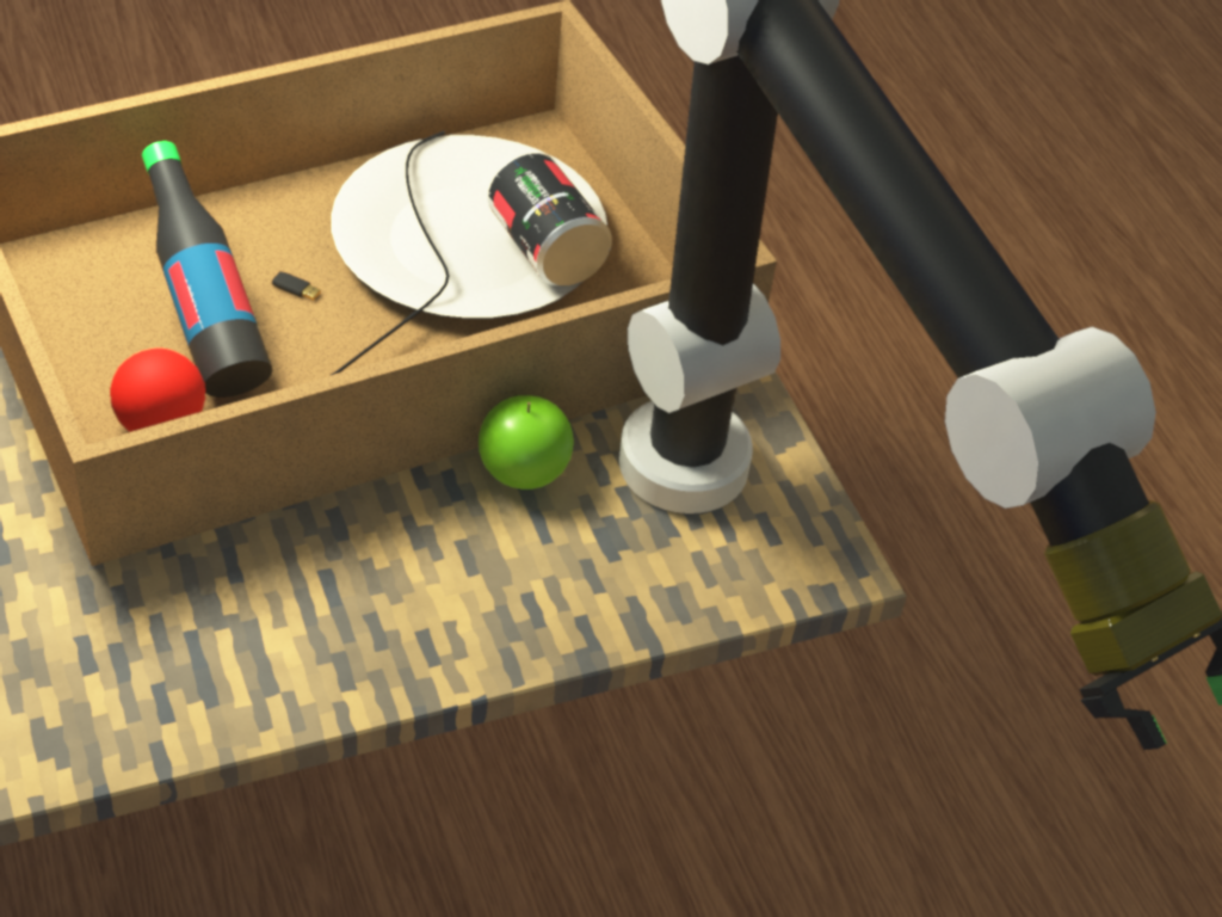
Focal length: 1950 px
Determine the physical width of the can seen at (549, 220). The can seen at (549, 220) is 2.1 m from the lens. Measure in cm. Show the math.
Depth ≈ 210.0 cm (your figure)
Opposite edges: (515, 244), (581, 195)
Apparent size = √((581 - 515)² + (244 - 195)²) = 82 px
Real size = depth · apparent size / focal length = 210.0 · 82 / 1950 = 8.8 cm
